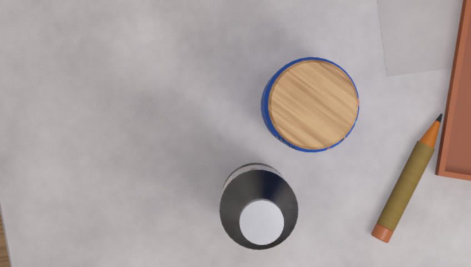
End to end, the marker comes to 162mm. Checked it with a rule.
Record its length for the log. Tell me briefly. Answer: 162mm, going by the figure you gave.
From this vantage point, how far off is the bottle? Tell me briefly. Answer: 1012mm from the camera.
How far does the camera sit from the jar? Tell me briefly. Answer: 1129mm from the camera.
